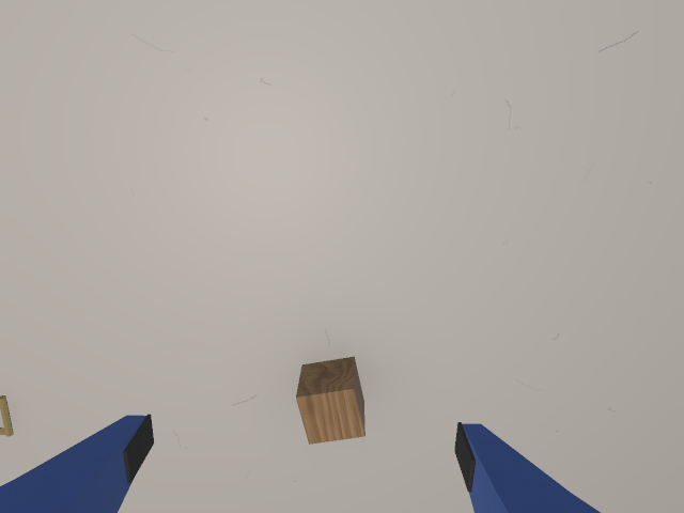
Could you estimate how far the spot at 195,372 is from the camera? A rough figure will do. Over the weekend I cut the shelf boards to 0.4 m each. 0.21 m.
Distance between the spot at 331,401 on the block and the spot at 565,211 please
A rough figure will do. 0.12 m.
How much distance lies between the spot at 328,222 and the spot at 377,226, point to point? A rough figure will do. 0.02 m.
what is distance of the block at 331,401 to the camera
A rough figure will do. 0.19 m.
